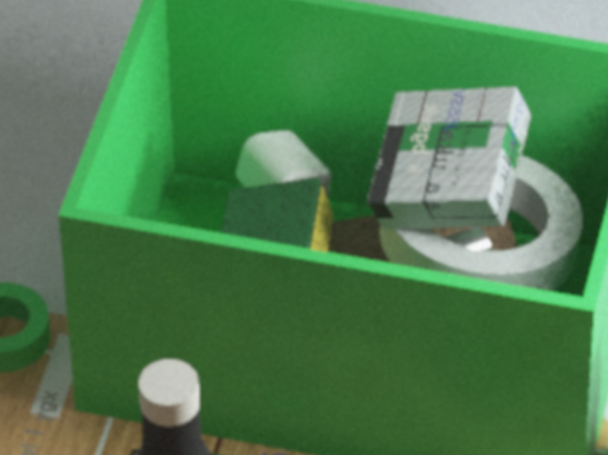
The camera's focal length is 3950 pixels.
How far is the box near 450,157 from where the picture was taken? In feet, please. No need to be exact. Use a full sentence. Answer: The box near 450,157 has a depth from the camera of 7 feet.
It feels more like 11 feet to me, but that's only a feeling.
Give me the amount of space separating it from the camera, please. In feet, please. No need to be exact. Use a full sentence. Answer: The box near 450,157 is at a depth of 7 feet.
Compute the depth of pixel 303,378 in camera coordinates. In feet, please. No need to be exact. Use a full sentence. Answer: Along the camera's viewing axis, pixel 303,378 is 7 feet out.
